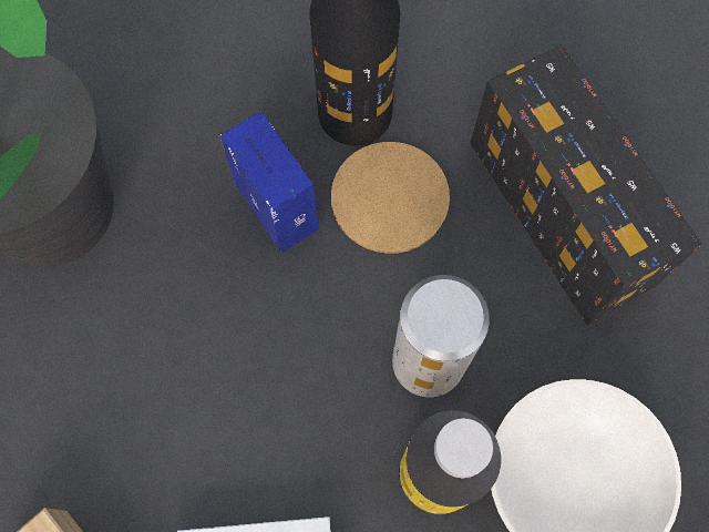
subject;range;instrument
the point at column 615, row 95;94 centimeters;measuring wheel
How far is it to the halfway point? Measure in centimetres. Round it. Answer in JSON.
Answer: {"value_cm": 47}
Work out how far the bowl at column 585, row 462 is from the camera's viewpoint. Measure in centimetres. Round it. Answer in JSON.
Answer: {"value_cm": 82}
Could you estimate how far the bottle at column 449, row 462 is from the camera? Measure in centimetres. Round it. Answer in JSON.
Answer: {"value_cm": 61}
